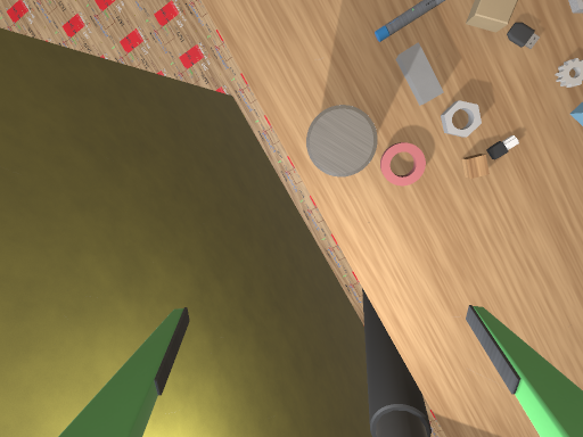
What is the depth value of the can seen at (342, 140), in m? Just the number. 0.374
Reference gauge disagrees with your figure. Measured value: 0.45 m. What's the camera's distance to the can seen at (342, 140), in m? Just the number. 0.45
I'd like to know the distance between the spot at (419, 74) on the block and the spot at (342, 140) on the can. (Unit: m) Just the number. 0.166
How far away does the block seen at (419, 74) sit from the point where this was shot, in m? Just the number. 0.505
